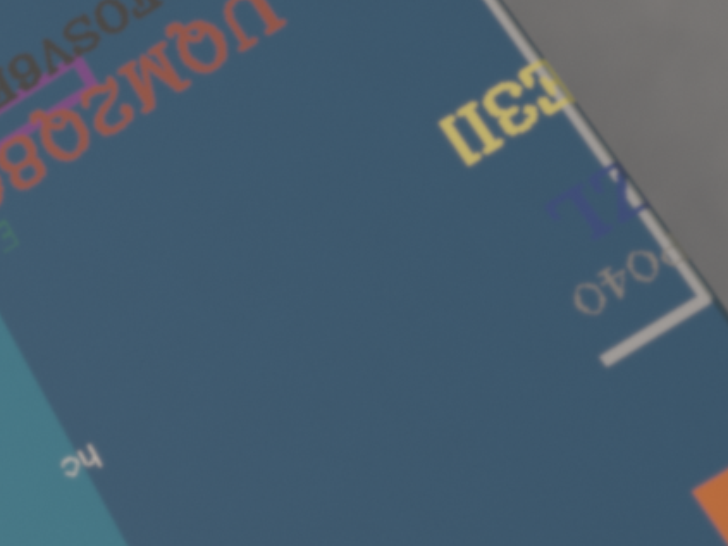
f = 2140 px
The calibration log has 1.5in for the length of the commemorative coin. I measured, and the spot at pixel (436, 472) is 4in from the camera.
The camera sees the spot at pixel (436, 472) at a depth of 4in.
